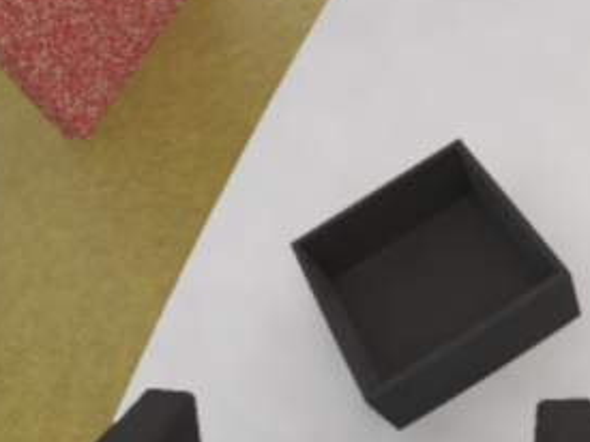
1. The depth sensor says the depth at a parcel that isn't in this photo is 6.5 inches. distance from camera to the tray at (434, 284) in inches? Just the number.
12.2
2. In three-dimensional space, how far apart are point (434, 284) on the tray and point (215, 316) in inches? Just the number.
4.9
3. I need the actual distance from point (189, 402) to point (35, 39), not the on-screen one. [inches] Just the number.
73.1
